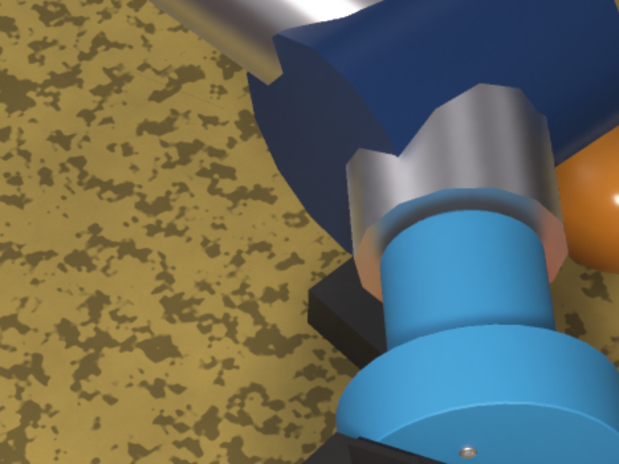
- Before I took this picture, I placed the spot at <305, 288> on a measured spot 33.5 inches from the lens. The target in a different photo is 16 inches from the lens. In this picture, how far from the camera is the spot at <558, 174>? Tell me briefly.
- The spot at <558, 174> sits 32.7 inches from the camera.
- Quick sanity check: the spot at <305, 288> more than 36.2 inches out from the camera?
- no
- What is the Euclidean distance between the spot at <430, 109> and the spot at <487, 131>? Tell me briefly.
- The straight-line distance between the spot at <430, 109> and the spot at <487, 131> is 0.6 inches.
